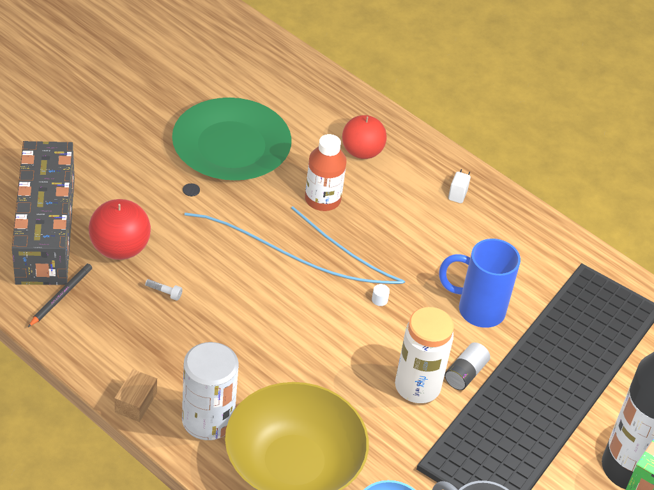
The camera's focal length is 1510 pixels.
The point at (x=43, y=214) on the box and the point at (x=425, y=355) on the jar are 0.6 m apart.
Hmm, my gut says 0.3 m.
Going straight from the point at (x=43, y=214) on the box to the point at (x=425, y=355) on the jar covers 0.6 m.
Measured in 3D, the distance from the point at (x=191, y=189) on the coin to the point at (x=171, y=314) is 0.2 m.
